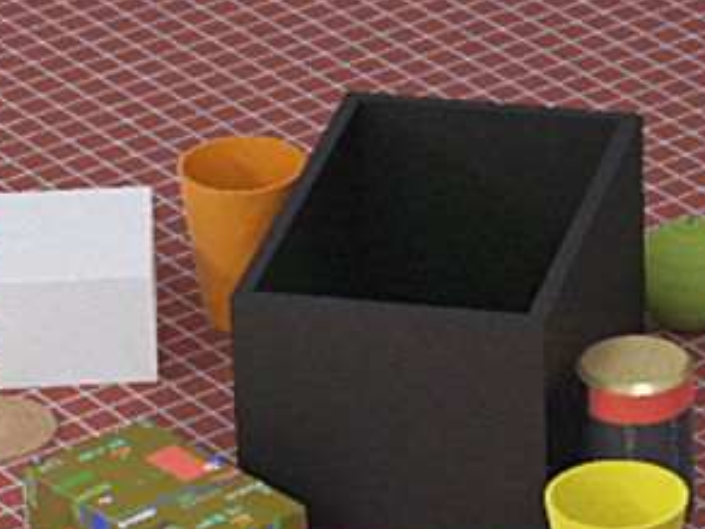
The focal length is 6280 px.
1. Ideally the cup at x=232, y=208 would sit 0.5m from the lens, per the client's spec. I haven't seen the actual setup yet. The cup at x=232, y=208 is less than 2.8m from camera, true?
No.
